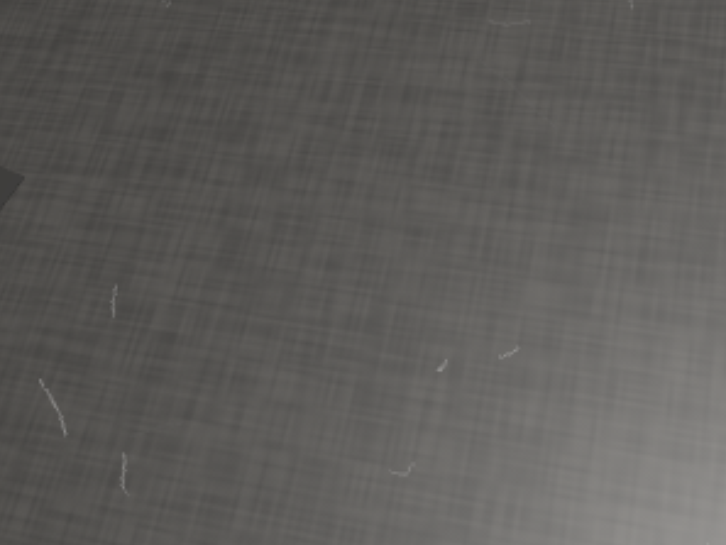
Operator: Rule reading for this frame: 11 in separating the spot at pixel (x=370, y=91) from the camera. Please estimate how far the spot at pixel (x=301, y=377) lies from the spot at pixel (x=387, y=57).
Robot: As the crow flies, the spot at pixel (x=301, y=377) to the spot at pixel (x=387, y=57) is 4.2 in.
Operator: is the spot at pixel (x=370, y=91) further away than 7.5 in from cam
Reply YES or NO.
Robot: YES
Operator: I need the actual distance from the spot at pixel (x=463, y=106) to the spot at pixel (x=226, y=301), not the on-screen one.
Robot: Going straight from the spot at pixel (x=463, y=106) to the spot at pixel (x=226, y=301) covers 3.5 in.
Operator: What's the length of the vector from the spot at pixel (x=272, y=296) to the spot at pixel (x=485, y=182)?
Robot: The Euclidean distance from the spot at pixel (x=272, y=296) to the spot at pixel (x=485, y=182) measures 2.6 in.
